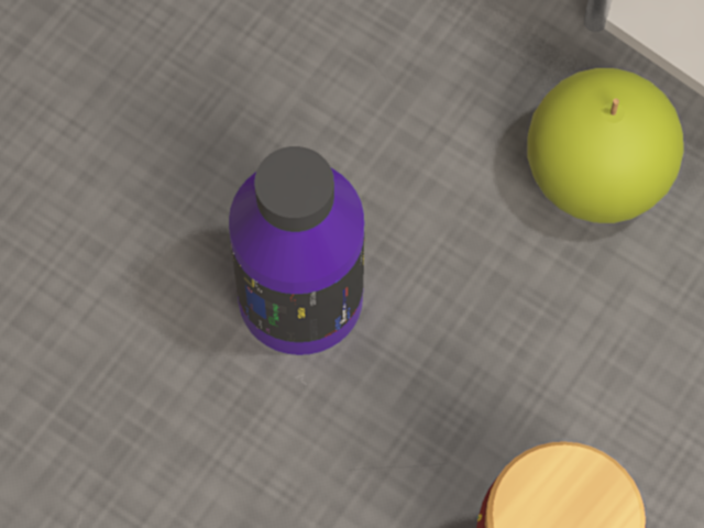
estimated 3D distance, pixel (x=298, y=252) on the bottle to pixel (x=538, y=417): 0.139 meters
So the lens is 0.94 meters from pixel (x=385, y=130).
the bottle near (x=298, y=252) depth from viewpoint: 0.816 meters
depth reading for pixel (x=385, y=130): 0.94 meters
